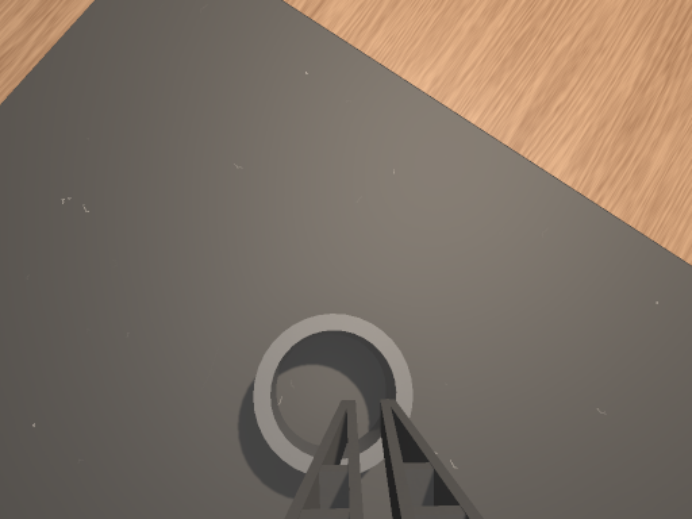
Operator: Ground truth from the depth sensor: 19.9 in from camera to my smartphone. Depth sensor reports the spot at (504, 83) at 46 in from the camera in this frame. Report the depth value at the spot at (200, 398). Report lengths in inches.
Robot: 15.1 in
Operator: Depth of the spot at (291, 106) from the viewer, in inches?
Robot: 17 in
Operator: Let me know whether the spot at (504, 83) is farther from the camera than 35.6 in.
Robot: Yes
